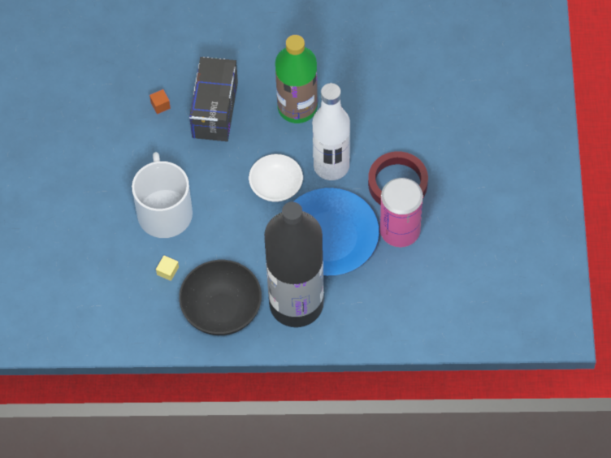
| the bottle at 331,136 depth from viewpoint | 3.23 metres |
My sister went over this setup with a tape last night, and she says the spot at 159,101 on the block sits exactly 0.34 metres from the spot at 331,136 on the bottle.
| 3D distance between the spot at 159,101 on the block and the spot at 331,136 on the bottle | 0.34 metres |
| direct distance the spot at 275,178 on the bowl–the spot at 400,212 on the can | 0.27 metres |
